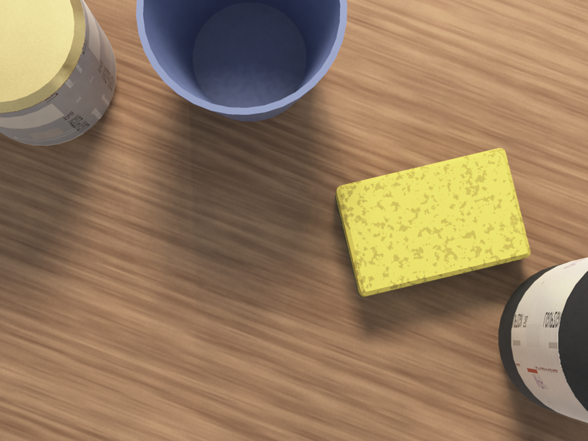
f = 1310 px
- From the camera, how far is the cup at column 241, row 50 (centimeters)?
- 67 centimetres
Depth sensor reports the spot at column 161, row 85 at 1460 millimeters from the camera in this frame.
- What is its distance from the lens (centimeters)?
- 146 centimetres
